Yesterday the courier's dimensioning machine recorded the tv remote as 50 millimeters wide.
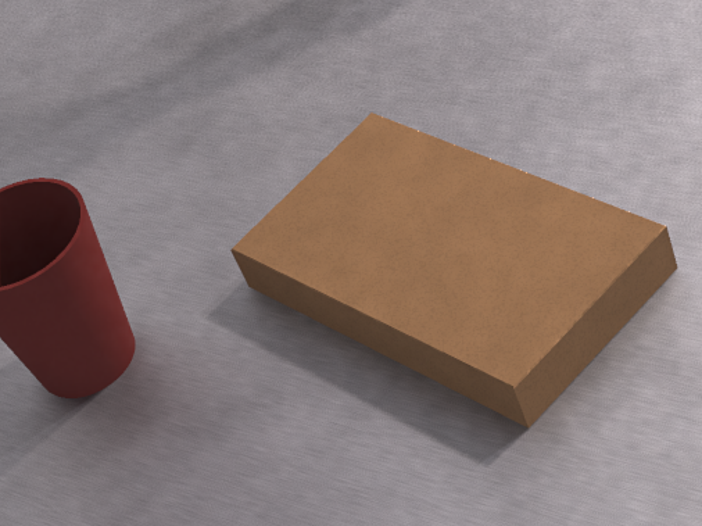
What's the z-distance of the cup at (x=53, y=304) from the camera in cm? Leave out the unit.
108.1

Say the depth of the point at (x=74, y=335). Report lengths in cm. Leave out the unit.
110.5

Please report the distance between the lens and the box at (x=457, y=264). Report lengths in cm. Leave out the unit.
107.8

